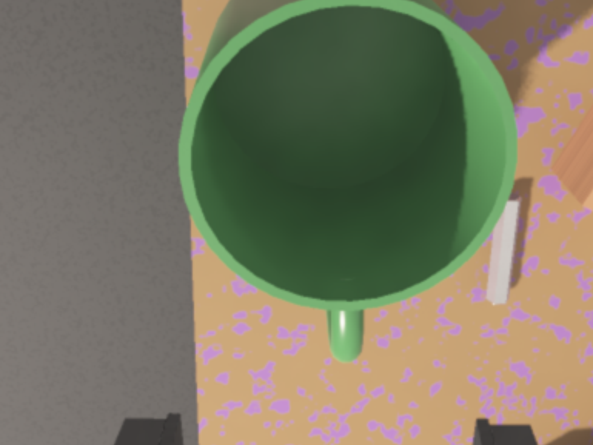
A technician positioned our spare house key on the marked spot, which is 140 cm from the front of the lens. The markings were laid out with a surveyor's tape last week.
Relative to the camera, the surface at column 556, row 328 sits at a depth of 31.8 cm.
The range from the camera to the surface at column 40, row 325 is 31.1 cm.
